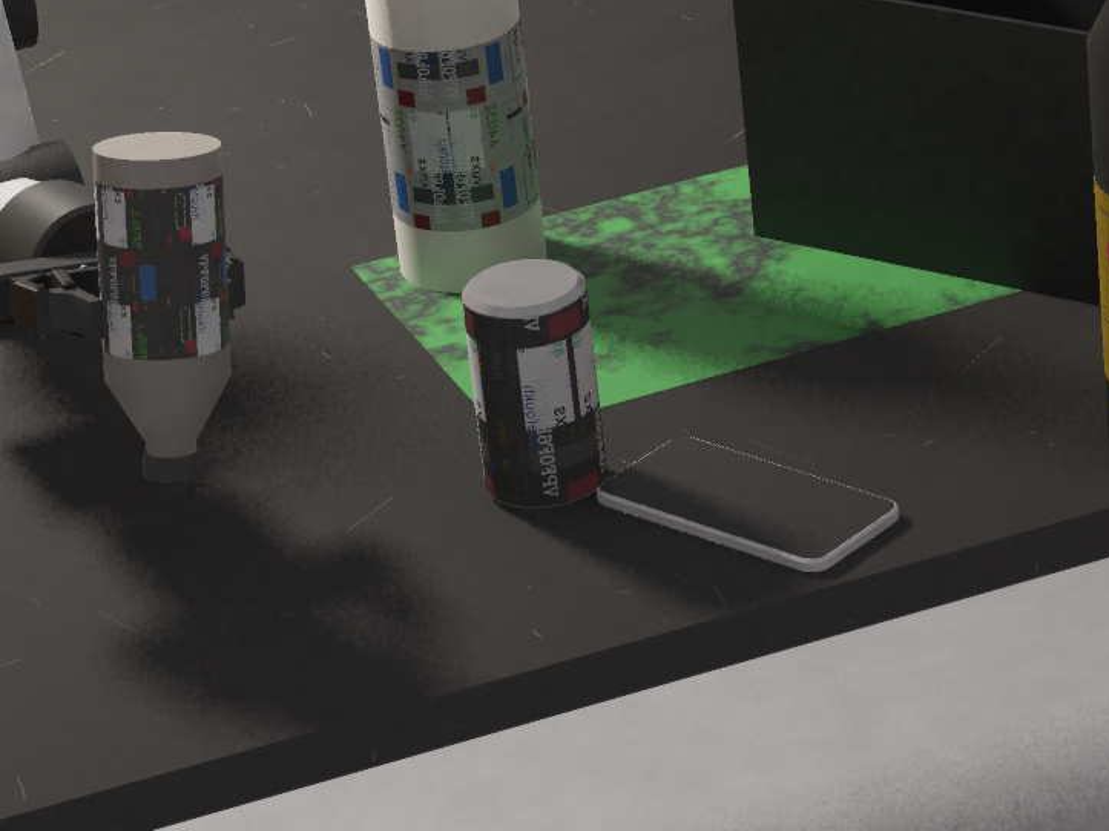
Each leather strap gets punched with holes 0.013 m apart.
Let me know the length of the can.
0.13 m.

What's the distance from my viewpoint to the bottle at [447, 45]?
2.52 m.

